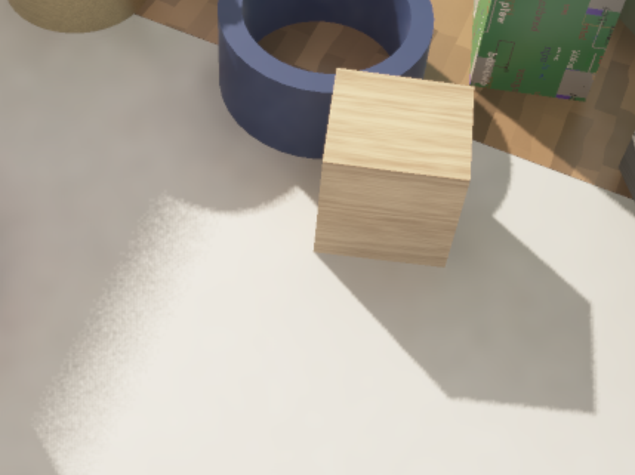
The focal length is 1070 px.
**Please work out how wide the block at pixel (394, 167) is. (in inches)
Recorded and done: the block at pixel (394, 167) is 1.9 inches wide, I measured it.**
1.9 inches

